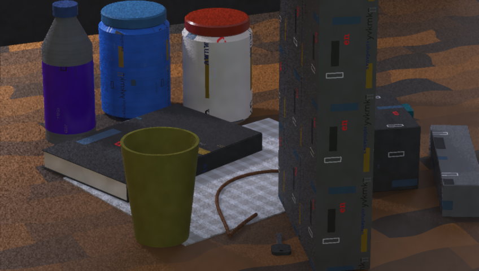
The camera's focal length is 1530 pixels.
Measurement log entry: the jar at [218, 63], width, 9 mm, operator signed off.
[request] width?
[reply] 9 mm can't be right. It looks like about 9 centimetres.
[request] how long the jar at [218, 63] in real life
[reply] 14 centimetres
